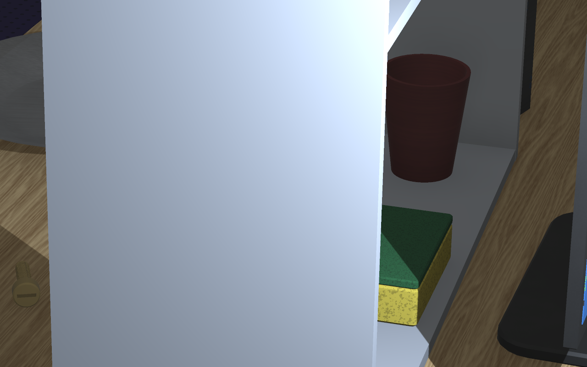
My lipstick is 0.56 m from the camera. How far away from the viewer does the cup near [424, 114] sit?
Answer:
1.69 m
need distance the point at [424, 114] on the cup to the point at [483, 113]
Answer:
0.1 m
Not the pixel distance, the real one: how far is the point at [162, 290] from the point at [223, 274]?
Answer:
0.04 m
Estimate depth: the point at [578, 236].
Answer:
1.23 m
